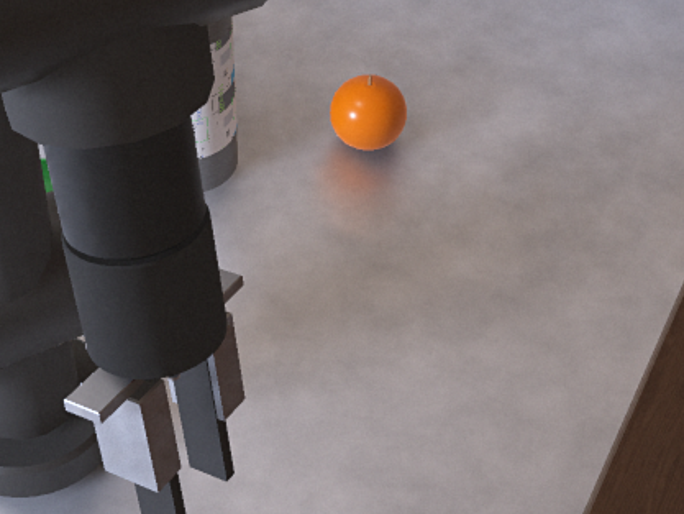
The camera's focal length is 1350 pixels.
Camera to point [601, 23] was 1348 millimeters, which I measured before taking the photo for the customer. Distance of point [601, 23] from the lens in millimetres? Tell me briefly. According to the information above, 1348 mm.
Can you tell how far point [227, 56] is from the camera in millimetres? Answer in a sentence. The camera is 1089 mm from point [227, 56].
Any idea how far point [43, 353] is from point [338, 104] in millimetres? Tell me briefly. Straight line: 398 mm.
